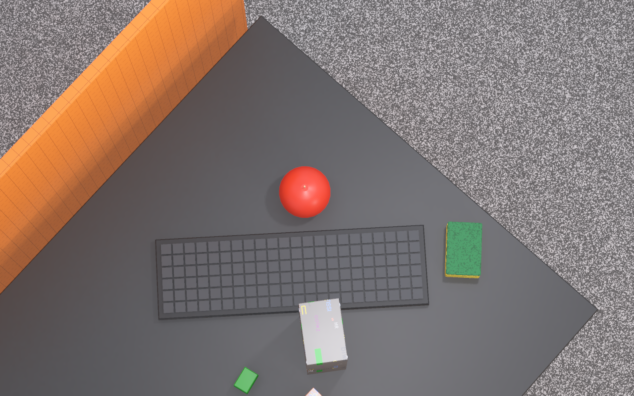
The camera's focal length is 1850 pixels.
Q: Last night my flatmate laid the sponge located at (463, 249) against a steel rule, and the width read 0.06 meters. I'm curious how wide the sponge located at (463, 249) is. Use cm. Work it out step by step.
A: True size = 6.0 cm (from the question)
There's nothing to calculate: the width is 6.0 cm.
